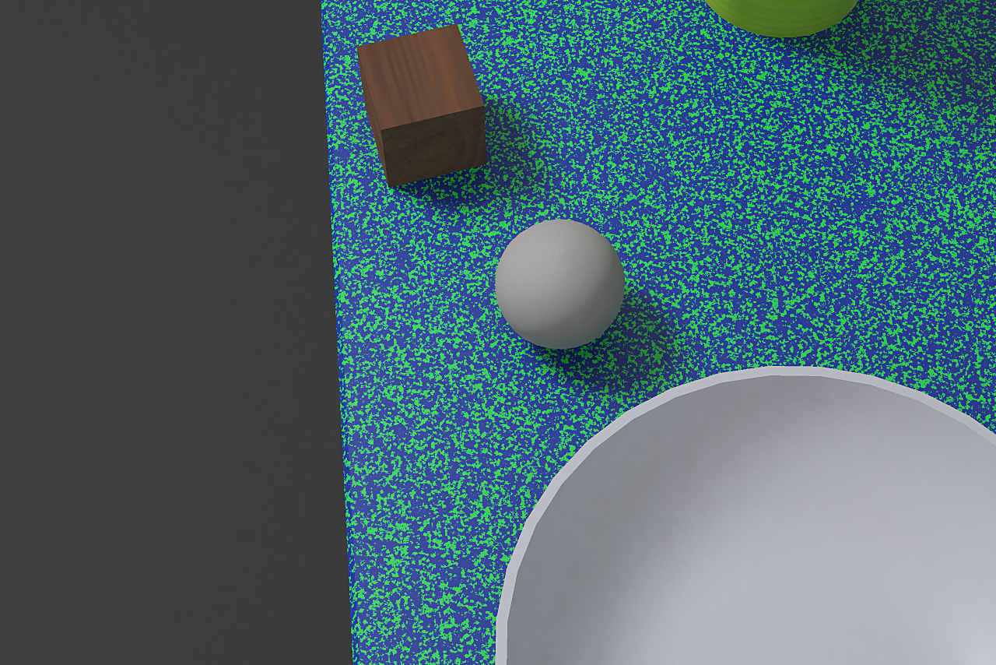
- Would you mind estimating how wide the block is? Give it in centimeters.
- 3.7 centimeters
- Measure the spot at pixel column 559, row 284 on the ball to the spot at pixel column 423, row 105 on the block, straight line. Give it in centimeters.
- 7.9 centimeters
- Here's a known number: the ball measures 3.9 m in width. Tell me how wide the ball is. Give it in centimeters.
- Roughly 3.9 centimeters. The 3.9 m figure must have the wrong number or unit.
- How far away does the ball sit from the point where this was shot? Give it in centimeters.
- 48.4 centimeters
